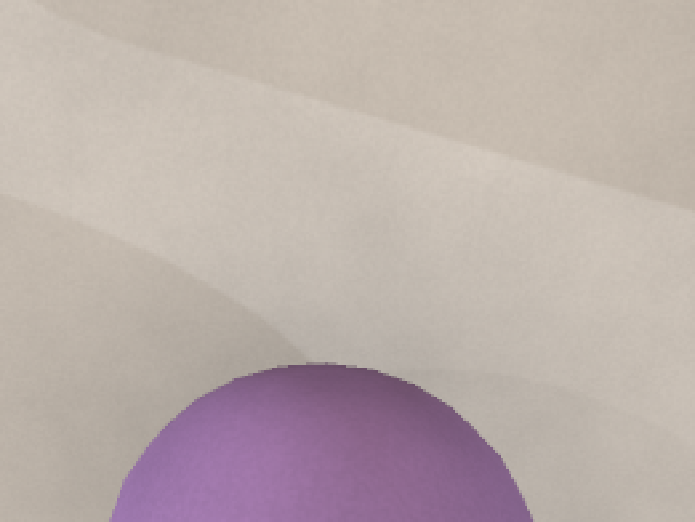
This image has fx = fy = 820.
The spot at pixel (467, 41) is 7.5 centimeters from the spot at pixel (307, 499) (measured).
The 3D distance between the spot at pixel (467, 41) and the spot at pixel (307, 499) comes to 7.5 centimeters.
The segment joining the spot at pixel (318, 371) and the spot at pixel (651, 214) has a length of 6.4 centimeters.
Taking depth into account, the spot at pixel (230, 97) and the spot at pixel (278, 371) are 4.5 centimeters apart.
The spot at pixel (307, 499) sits 9.6 centimeters from the camera.
